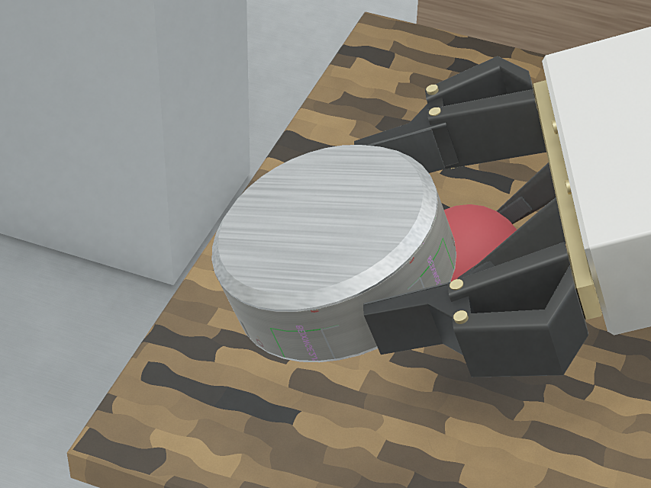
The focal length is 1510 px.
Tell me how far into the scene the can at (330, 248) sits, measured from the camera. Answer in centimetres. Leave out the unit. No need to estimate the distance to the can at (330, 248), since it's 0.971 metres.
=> 97.1
